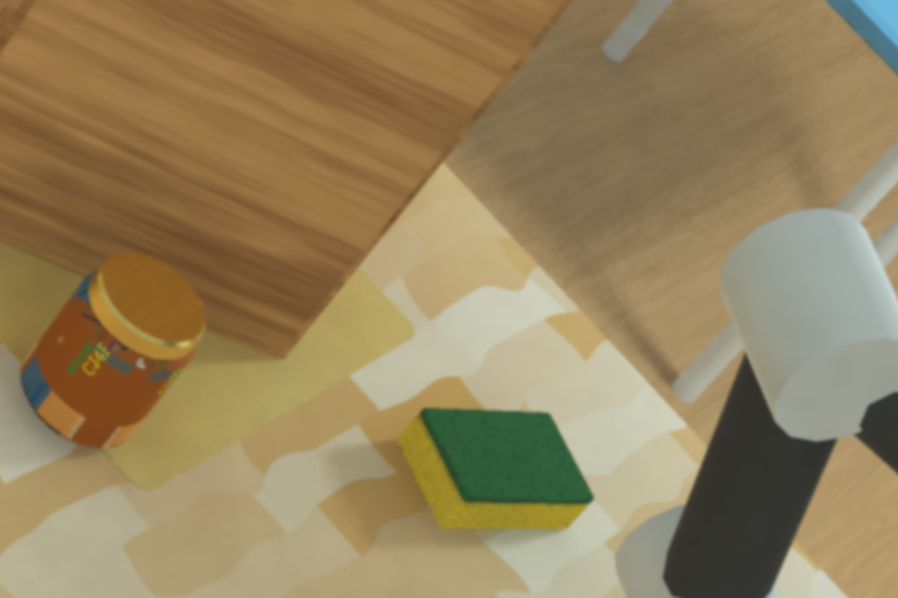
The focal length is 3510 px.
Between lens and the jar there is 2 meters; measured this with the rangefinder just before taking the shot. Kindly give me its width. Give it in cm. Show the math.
Depth ≈ 200.0 cm (from the question)
Opposite edges: (60, 310), (166, 389)
Apparent size = √((166 − 60)² + (389 − 310)²) = 132 px
True size = depth × apparent size / focal length = 200.0 × 132 / 3510 = 7.5 cm
